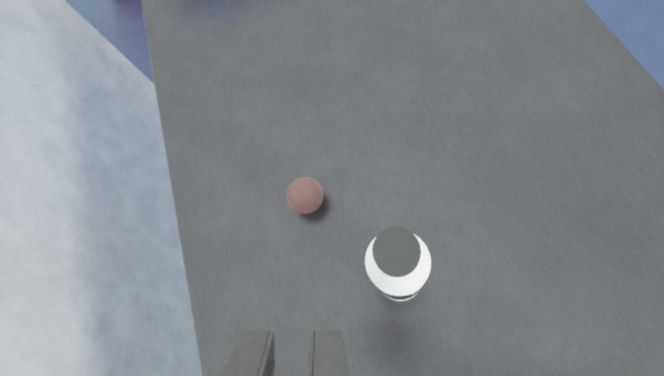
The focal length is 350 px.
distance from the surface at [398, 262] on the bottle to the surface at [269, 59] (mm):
369
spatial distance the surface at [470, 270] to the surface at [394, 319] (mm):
89
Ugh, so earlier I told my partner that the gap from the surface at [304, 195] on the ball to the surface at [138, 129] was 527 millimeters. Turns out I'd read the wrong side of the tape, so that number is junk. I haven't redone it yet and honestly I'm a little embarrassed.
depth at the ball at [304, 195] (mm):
361
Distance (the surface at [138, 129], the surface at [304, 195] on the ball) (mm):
744
